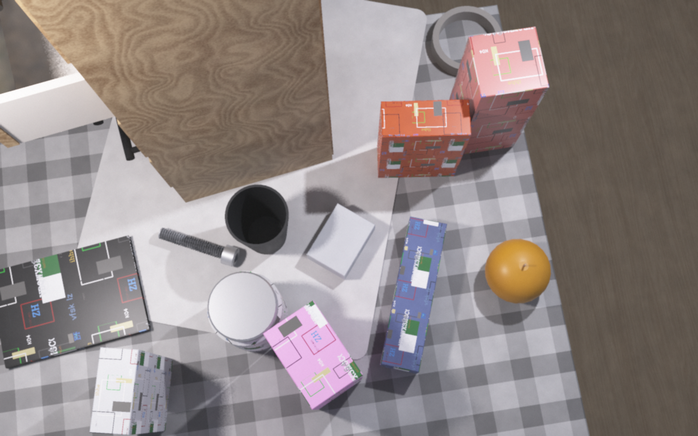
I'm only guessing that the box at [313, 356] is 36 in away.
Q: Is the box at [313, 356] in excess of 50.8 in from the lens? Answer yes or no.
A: no
